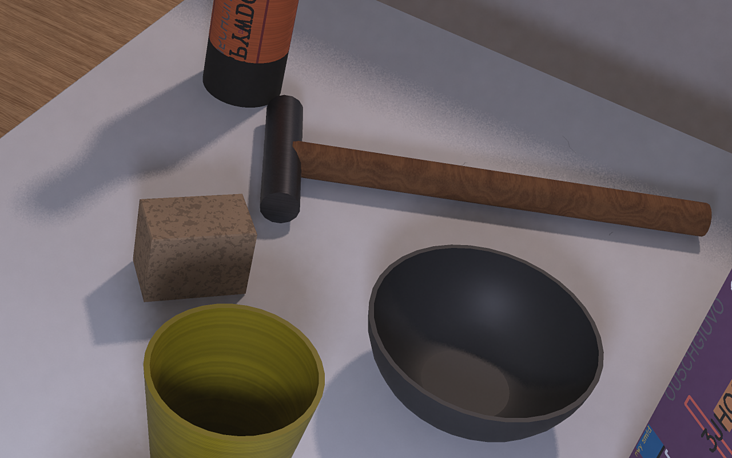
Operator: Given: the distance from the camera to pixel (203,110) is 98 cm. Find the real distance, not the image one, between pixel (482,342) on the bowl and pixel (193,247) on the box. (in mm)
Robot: About 205 mm.
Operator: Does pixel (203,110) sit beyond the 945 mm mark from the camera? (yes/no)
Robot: Yes.
